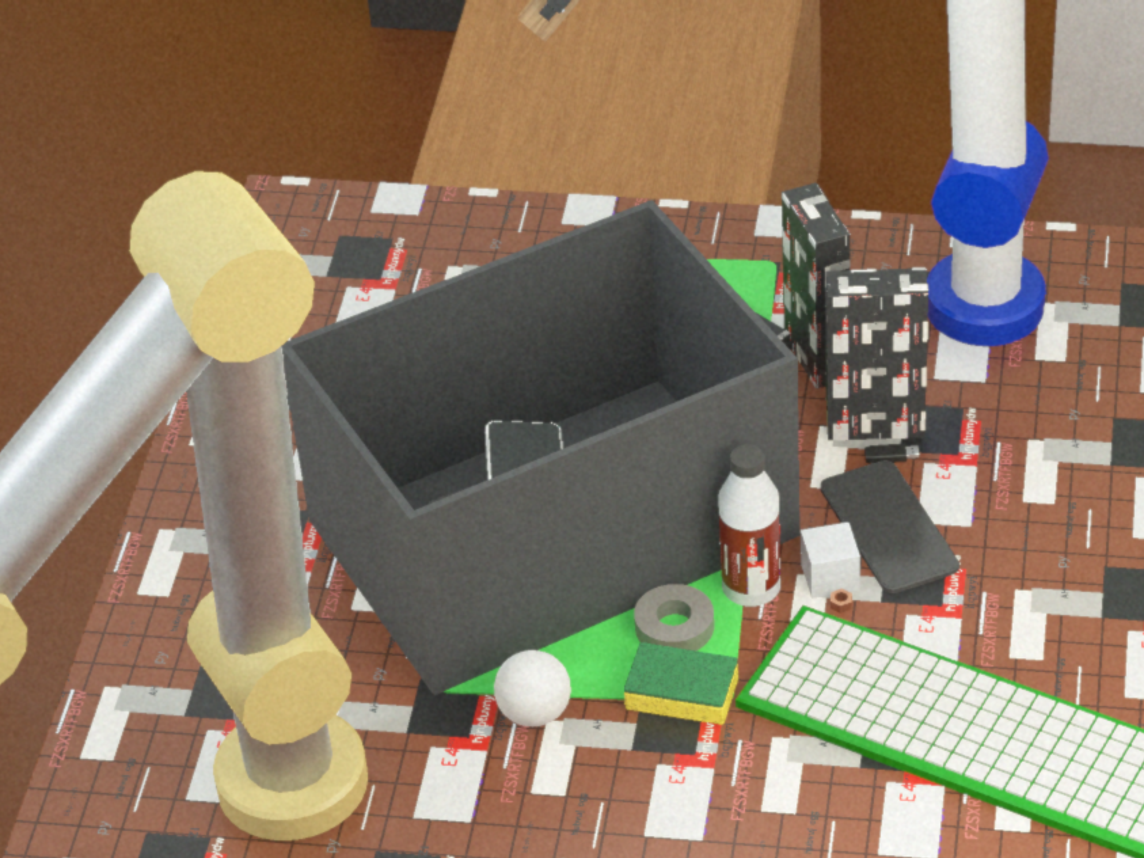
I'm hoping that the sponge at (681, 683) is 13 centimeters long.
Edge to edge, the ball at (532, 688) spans 6 centimeters.
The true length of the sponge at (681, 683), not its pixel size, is 9 centimeters.
